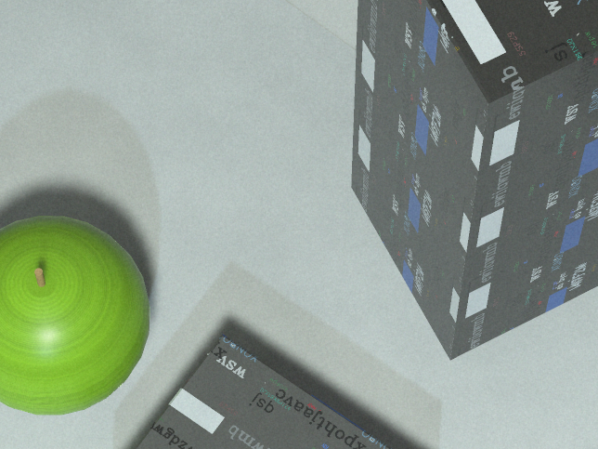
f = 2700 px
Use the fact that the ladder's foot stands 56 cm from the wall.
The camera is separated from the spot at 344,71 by 94.3 cm.
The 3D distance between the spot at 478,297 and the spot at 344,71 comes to 12.3 cm.
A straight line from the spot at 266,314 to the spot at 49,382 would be 9 cm long.
